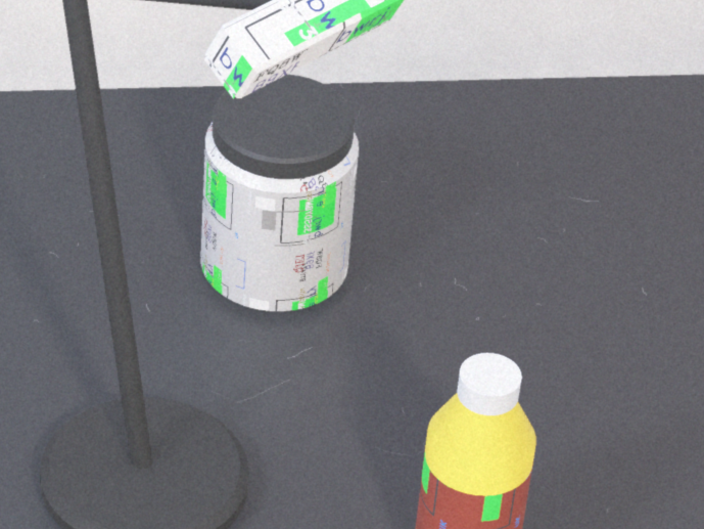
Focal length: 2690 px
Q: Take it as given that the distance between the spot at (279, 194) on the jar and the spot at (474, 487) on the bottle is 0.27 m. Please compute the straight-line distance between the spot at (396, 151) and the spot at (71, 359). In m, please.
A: About 0.31 m.
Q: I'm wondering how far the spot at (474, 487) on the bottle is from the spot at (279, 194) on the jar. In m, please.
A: 0.27 m.
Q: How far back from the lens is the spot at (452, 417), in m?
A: About 1.53 m.
